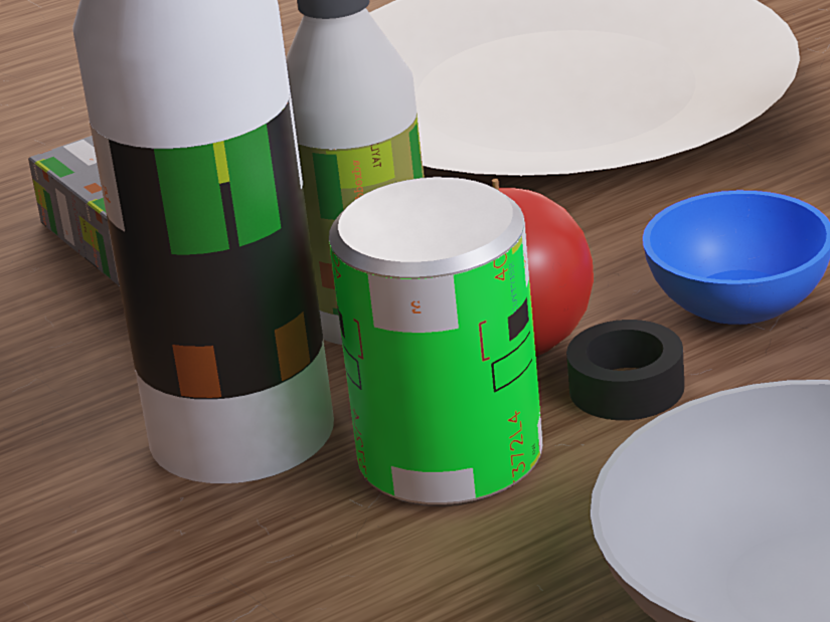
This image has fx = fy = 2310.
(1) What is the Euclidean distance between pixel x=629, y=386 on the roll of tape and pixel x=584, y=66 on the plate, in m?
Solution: 0.336
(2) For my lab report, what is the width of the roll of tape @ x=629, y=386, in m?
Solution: 0.047
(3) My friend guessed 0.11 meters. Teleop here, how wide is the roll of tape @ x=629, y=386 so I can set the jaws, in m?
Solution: 0.047
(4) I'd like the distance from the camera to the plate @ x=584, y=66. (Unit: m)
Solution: 1.233
